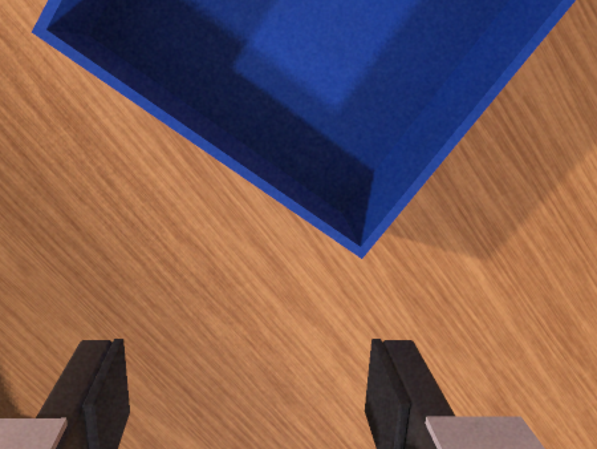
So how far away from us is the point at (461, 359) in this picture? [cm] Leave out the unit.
34.1
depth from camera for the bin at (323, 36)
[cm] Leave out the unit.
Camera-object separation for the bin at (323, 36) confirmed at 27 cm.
27
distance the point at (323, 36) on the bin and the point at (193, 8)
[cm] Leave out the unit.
7
